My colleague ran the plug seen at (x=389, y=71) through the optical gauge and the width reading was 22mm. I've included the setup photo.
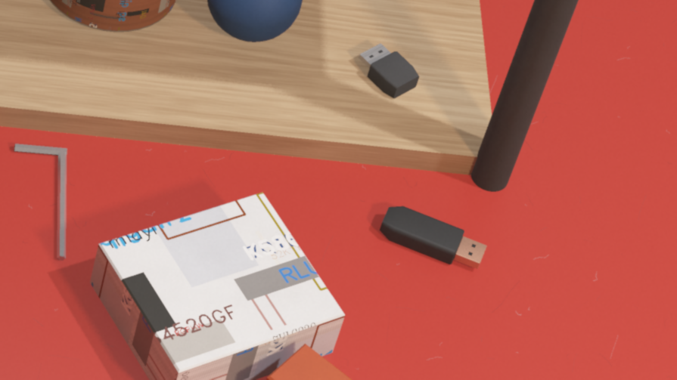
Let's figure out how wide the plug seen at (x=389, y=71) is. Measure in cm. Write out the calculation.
Real size = 2.2 cm, as given
So the width is 2.2 cm.
